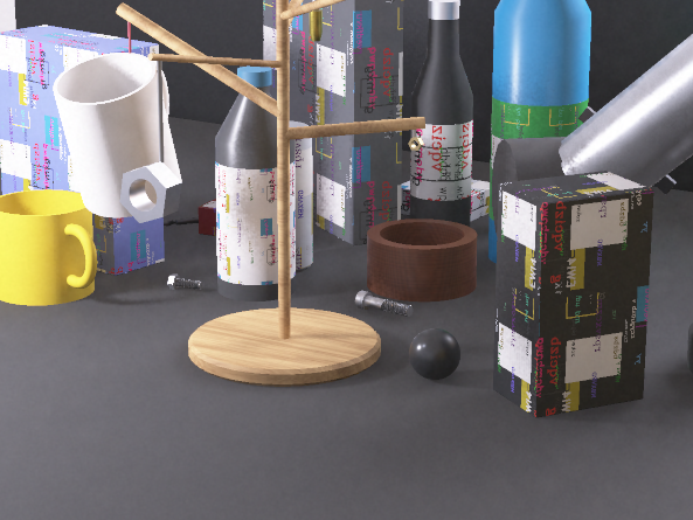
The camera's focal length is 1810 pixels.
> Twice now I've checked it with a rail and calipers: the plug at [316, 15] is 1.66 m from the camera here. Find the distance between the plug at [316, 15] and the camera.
1.66 m
